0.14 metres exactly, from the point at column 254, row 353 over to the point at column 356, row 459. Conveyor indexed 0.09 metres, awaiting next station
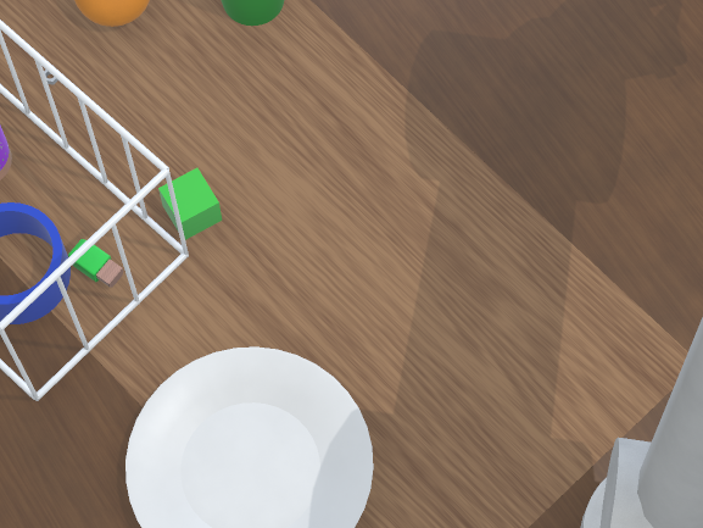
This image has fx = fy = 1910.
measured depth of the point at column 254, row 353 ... 1.79 metres
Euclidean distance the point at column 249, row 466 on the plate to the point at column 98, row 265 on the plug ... 0.24 metres
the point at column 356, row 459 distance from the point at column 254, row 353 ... 0.14 metres
